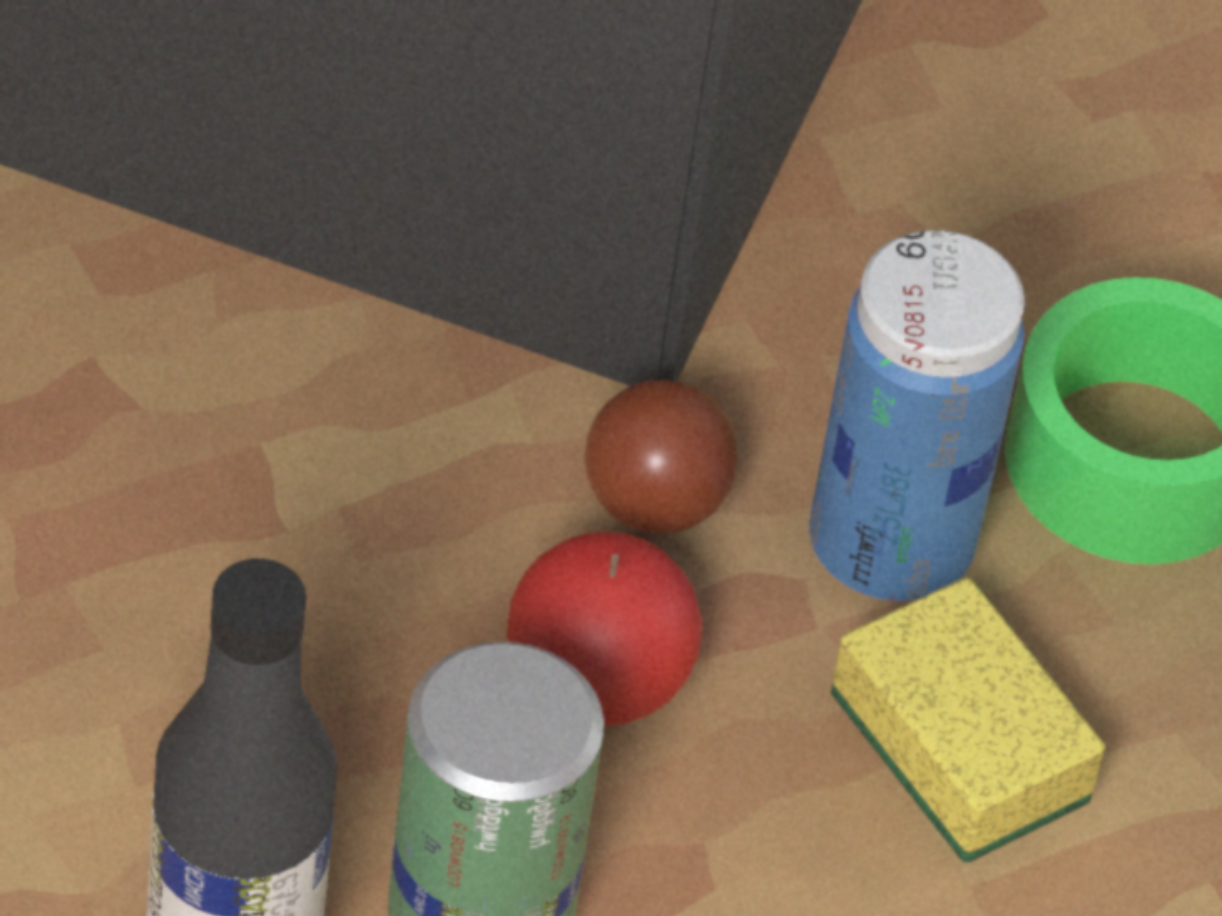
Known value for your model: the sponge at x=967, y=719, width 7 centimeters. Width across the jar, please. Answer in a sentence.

The jar has a width of 7 centimeters.

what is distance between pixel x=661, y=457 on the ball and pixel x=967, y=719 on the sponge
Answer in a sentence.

Between pixel x=661, y=457 on the ball and pixel x=967, y=719 on the sponge, the distance is 16 centimeters.

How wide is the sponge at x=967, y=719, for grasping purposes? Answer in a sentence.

Width-wise, the sponge at x=967, y=719 comes in at 7 centimeters.

